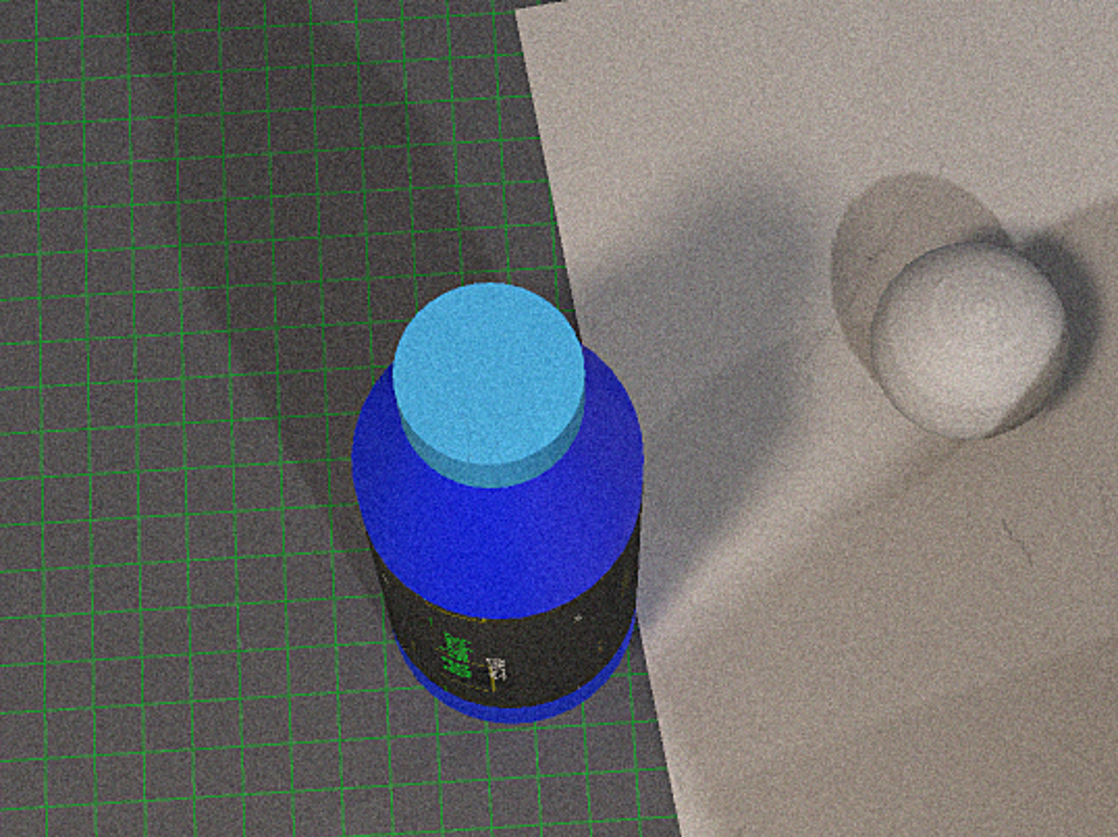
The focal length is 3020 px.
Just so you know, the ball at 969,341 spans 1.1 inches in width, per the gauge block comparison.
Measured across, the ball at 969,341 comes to 1.1 inches.
